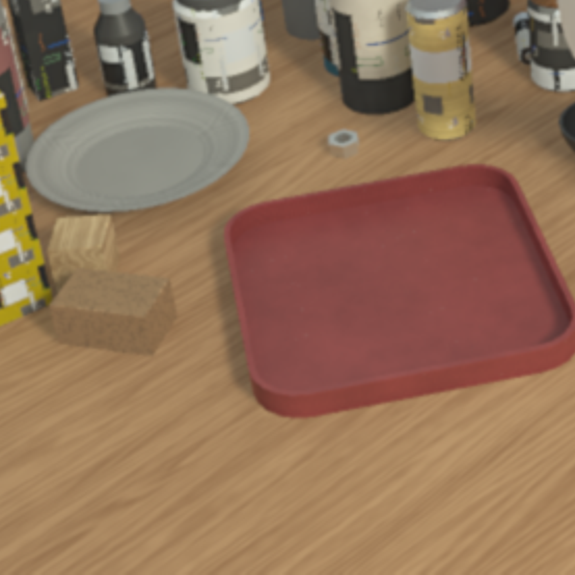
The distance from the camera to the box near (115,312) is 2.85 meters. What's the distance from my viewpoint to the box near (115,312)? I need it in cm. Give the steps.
Depth = 285.0 cm (from the question)
Answer: 285.0 cm
